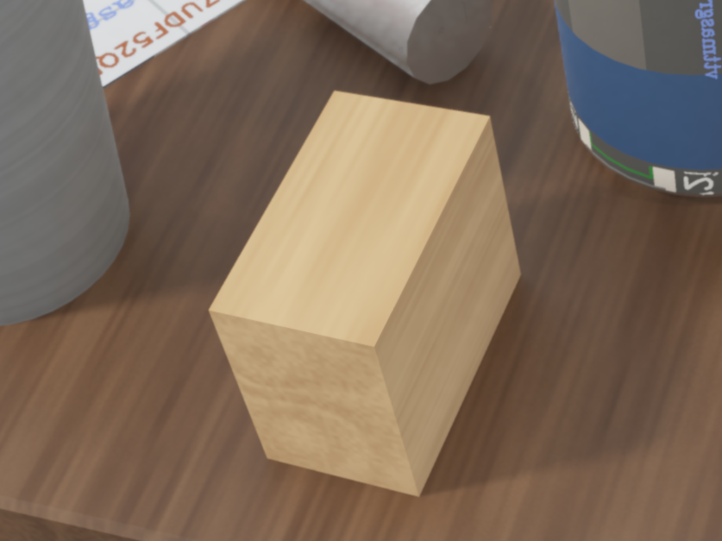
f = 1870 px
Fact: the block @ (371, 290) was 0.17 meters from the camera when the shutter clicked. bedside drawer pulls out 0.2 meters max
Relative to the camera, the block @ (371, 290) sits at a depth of 0.17 meters.
